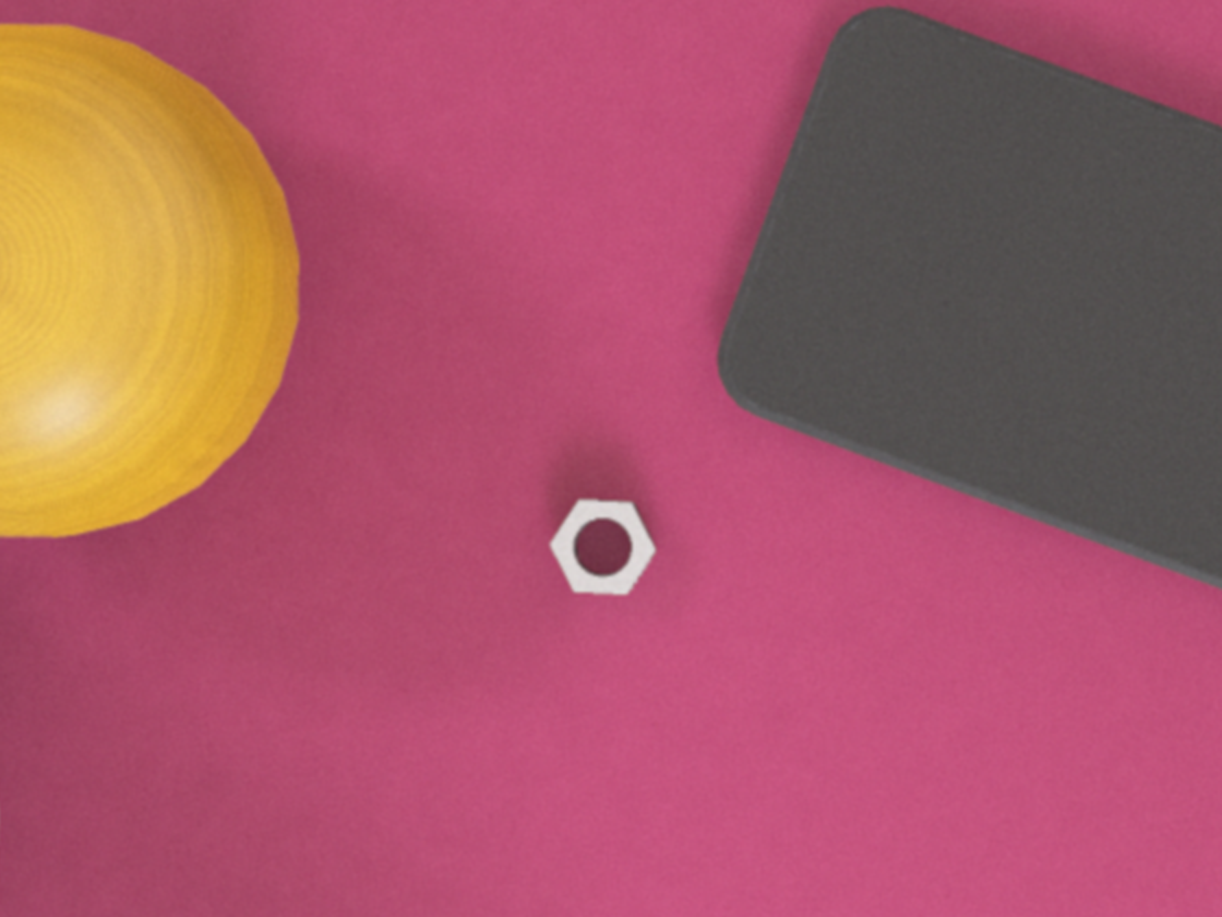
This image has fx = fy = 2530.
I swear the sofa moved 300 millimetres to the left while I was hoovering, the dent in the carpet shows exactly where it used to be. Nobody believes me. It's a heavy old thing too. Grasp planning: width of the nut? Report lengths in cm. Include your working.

Depth ≈ 44.7 cm
Opposite edges: (553, 546), (655, 546)
Size in the image = 655 − 553 = 102 px
Actual size = depth × size in the image / focal length = 44.7 × 102 / 2530 = 1.8 cm
